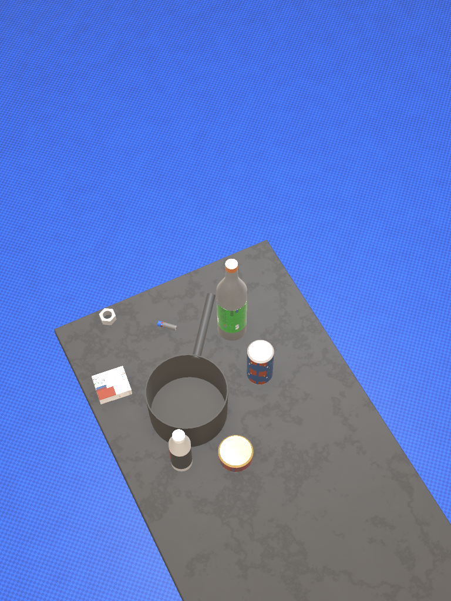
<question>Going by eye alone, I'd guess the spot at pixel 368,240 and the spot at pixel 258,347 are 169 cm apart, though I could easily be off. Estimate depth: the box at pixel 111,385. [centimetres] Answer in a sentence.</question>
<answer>Measured from the camera, the box at pixel 111,385 is 247cm away.</answer>
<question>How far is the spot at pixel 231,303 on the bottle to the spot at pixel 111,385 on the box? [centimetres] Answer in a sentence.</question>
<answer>The 3D distance between the spot at pixel 231,303 on the bottle and the spot at pixel 111,385 on the box comes to 37cm.</answer>
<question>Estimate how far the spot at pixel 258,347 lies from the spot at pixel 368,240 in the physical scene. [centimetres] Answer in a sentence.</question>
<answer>The spot at pixel 368,240 and the spot at pixel 258,347 are 132cm apart.</answer>
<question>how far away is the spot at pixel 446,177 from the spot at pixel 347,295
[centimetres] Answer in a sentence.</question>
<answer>A straight line from the spot at pixel 347,295 to the spot at pixel 446,177 would be 67cm long.</answer>
